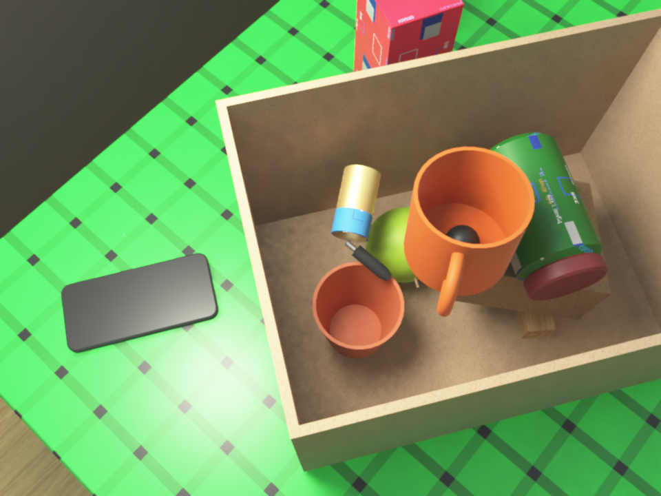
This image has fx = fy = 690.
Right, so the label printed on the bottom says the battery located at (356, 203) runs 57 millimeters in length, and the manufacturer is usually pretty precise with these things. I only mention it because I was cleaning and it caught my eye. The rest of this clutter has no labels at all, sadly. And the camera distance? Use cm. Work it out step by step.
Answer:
Actual size ≈ 5.7 cm (your figure)
Endpoints: (348, 240), (363, 166)
Size in the image = √((363 − 348)² + (240 − 166)²) = 76 px
Distance = focal length × actual size ÷ size in the image = 690 × 5.7 ÷ 76 = 51.8 cm
